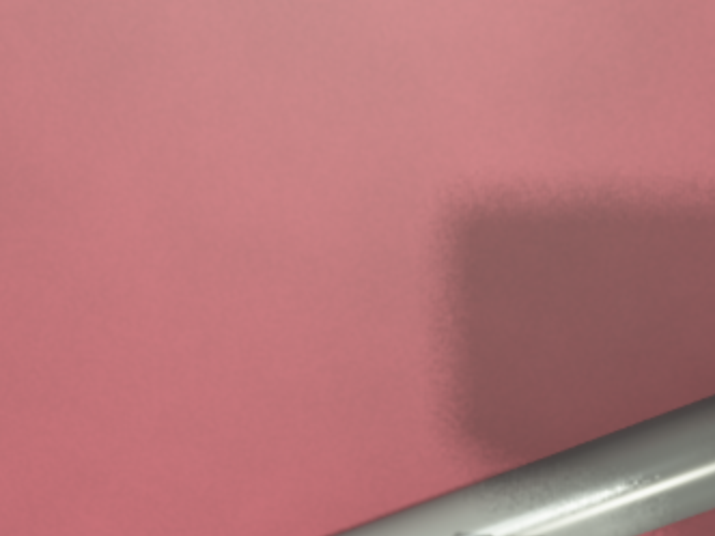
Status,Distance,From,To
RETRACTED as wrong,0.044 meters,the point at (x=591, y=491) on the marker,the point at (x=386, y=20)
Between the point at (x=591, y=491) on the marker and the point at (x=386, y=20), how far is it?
A straight line from the point at (x=591, y=491) on the marker to the point at (x=386, y=20) would be 0.06 meters long.

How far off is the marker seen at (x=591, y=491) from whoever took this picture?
Seen from the camera, the marker seen at (x=591, y=491) lies at a depth of 0.108 meters.

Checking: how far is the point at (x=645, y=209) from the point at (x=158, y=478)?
Taking depth into account, the point at (x=645, y=209) and the point at (x=158, y=478) are 0.072 meters apart.

